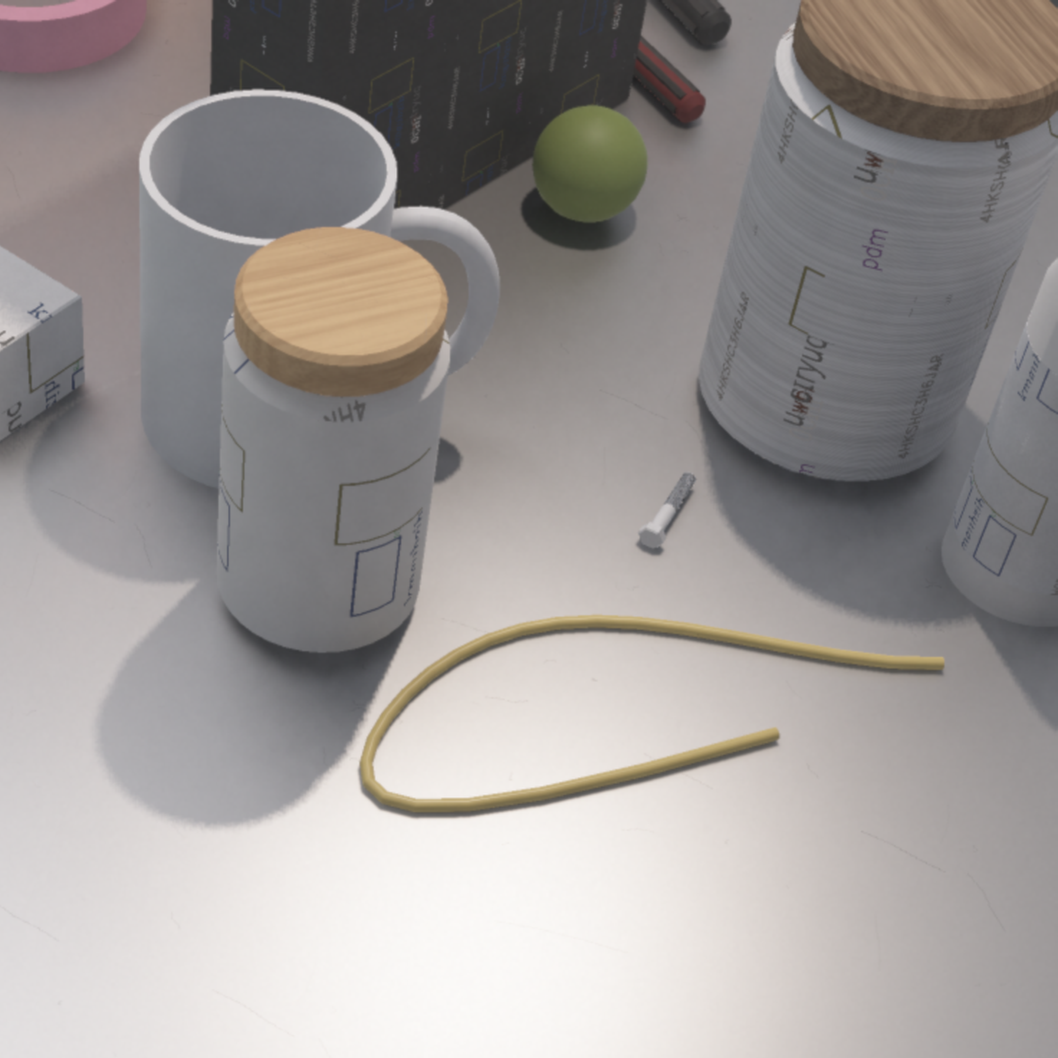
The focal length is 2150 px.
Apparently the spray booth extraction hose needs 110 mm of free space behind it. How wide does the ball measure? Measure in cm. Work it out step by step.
Depth ≈ 79.1 cm
Endpoints: (549, 204), (630, 123)
Apparent span = √((630 − 549)² + (204 − 123)²) = 115 px
True span = depth × apparent span / focal length = 79.1 × 115 / 2150 = 4.2 cm
